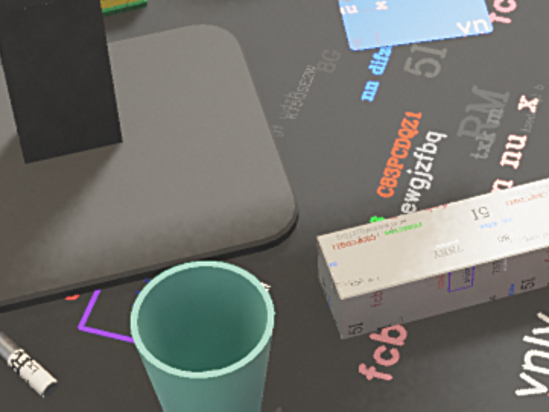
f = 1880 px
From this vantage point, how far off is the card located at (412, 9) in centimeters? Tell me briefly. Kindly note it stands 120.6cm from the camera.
It's 120.6cm, as stated.

